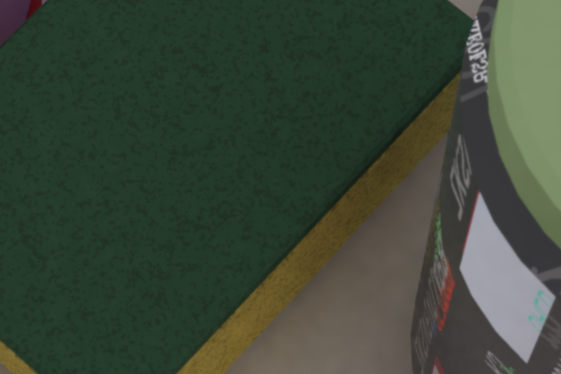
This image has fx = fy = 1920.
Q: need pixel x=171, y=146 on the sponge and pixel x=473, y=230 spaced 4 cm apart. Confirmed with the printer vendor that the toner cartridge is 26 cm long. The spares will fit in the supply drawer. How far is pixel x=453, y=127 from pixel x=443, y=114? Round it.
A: 11 cm
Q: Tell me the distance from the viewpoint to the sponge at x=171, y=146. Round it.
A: 37 cm
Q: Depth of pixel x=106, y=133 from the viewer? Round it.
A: 38 cm
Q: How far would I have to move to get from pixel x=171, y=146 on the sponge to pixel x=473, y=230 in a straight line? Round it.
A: 11 cm
